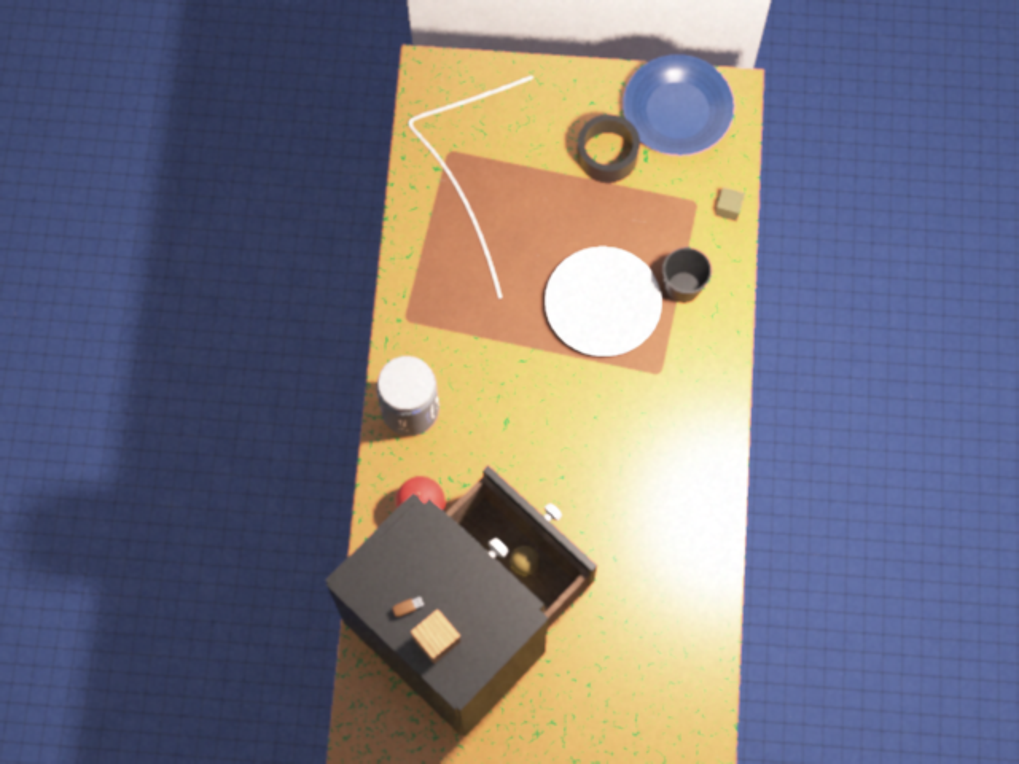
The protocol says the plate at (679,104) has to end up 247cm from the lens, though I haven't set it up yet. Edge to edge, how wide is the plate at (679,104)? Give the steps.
Distance ≈ 307.1 cm
Edges: (638, 131), (722, 76)
Apparent size = sqrt((722 - 638)^2 + (131 - 76)^2) = 100 px
Focal length ≈ 1930 px
Actual size = distance * apparent size / focal length = 307.1 * 100 / 1930 = 15.9 cm
